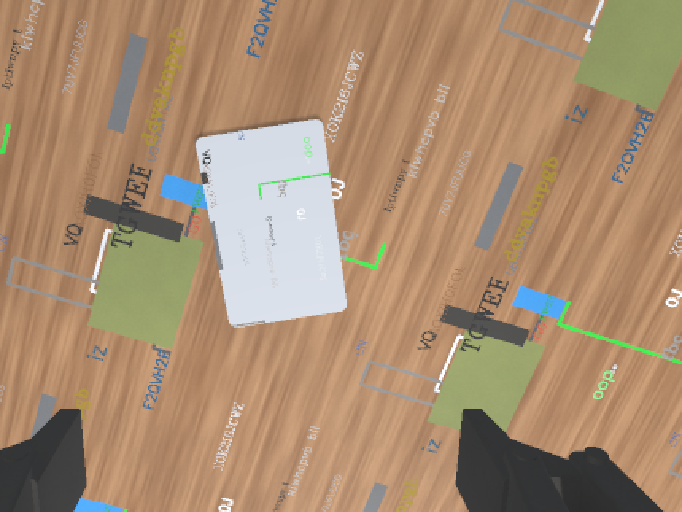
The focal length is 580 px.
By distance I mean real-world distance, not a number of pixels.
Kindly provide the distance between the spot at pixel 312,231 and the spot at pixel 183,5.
105 mm.
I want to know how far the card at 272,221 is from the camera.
249 mm.
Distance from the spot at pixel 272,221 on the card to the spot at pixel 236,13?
86 mm.
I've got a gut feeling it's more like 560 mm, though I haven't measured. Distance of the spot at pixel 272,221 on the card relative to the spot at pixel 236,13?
86 mm.
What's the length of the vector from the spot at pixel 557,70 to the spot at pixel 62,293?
232 mm.
